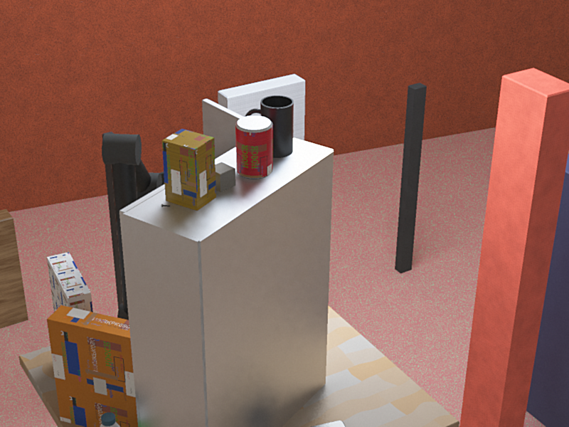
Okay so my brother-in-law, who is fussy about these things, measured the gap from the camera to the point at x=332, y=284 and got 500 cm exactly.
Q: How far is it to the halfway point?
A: 250 cm.
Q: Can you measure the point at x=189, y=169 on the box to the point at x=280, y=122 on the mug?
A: 32 cm.
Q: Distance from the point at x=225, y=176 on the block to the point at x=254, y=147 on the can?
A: 10 cm.
